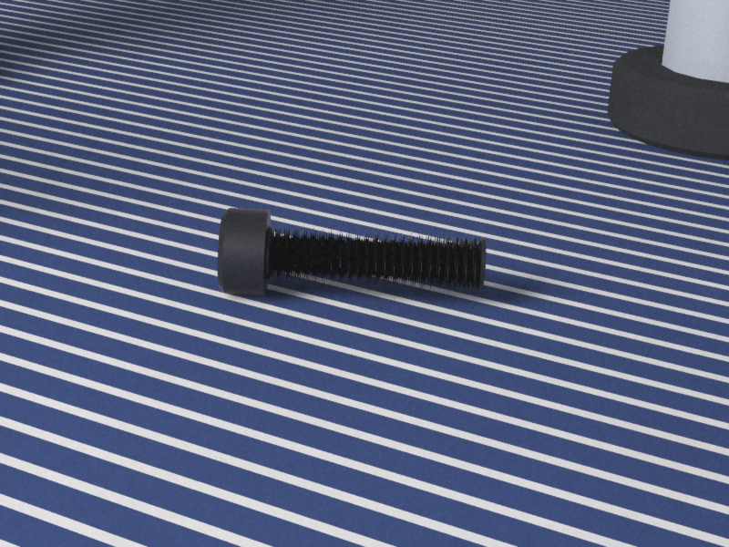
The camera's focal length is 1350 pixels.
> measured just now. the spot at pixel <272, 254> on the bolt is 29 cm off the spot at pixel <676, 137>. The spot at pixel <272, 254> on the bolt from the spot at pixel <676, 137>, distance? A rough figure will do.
29 cm.
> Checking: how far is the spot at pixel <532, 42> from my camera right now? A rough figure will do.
94 cm.
